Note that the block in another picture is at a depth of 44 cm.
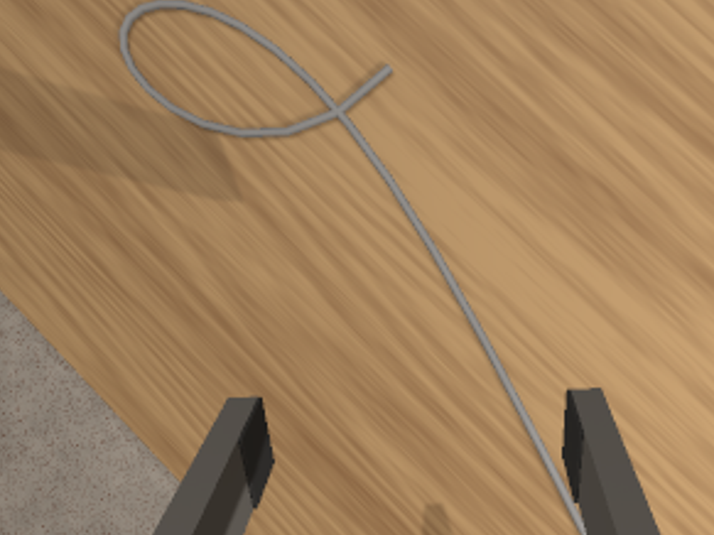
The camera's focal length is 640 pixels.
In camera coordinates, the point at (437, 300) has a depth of 27.6 cm.
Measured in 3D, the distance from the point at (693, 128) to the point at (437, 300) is 12.1 cm.
